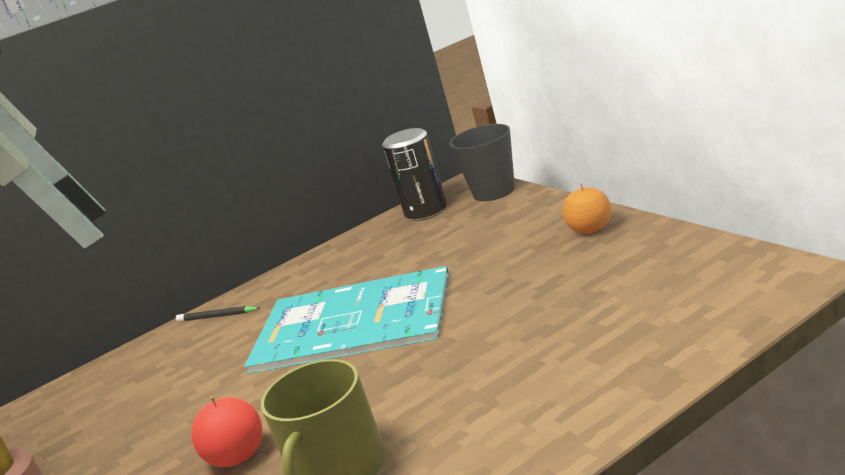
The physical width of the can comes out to 6.4 cm.
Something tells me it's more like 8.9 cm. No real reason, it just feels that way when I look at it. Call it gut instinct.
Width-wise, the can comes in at 6.4 cm.
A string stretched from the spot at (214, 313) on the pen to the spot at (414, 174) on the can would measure 33.6 cm.
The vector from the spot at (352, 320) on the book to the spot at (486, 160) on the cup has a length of 33.7 cm.
